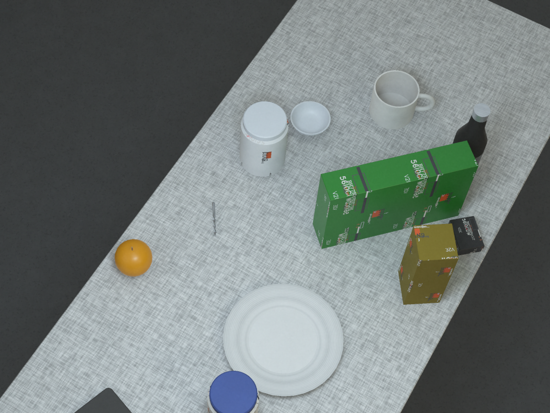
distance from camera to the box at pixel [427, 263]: 183 cm
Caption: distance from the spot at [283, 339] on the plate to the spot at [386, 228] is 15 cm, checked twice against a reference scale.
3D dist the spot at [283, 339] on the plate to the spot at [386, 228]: 15 cm
